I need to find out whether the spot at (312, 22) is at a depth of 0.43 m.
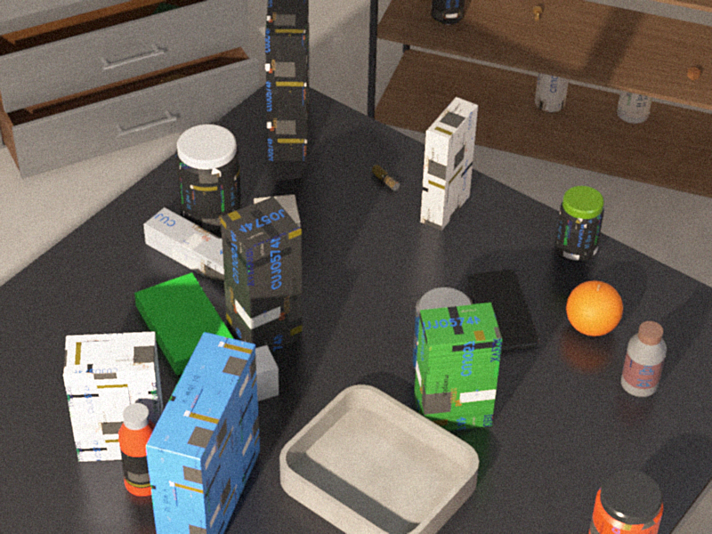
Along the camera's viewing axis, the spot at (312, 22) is 3.64 m out.
